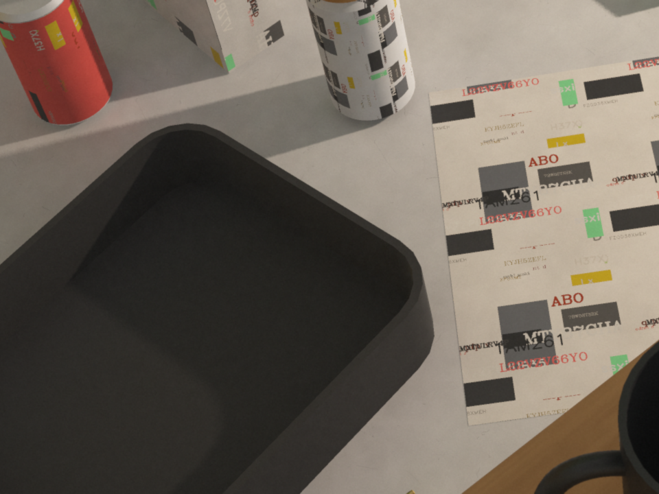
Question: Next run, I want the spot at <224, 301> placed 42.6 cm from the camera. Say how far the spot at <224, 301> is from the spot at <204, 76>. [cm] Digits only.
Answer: 22.6

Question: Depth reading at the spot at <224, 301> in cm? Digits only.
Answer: 117.2

